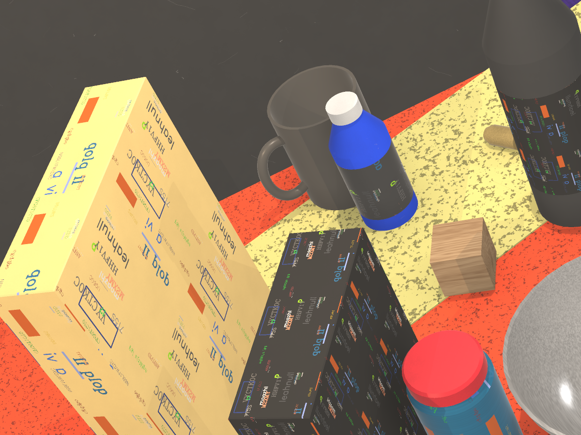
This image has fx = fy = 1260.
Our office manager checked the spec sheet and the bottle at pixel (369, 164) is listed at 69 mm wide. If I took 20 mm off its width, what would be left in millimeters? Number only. 49
